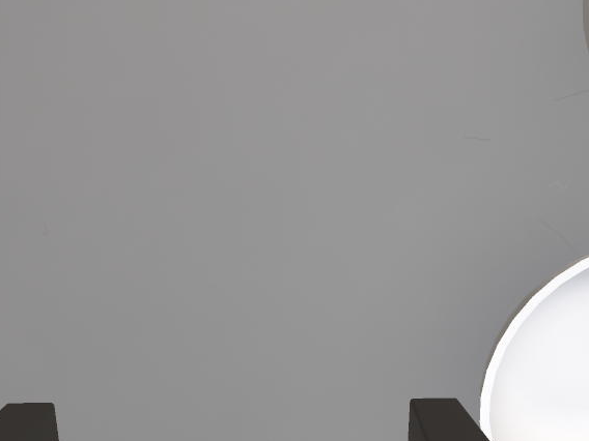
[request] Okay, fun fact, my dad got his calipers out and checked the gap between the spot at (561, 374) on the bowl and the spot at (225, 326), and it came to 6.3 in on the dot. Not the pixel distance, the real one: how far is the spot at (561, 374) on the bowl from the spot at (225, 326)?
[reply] 6.3 in.
